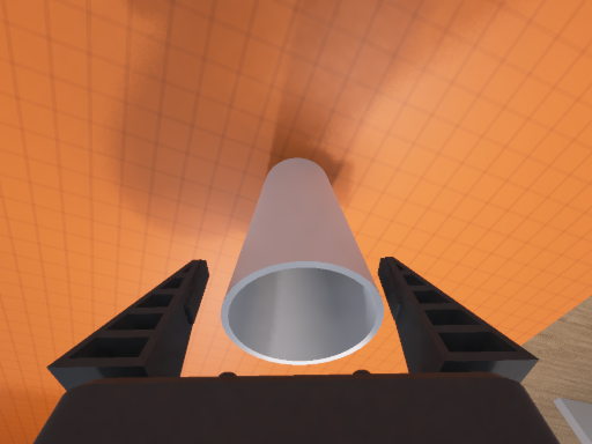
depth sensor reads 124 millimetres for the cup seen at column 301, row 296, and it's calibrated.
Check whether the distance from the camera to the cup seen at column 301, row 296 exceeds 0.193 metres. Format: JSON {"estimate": false}
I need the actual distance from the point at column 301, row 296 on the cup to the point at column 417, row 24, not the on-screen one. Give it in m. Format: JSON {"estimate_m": 0.12}
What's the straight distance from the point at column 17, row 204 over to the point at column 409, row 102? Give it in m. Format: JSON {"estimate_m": 0.211}
